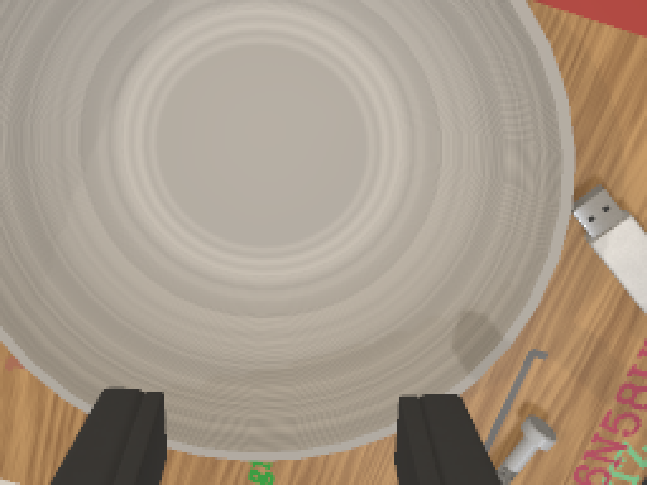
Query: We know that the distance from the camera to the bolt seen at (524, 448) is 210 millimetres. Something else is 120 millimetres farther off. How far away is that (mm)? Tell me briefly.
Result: It works out to 330 millimetres.
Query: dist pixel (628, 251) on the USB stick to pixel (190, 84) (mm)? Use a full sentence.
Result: The vector from pixel (628, 251) on the USB stick to pixel (190, 84) has a length of 126 millimetres.
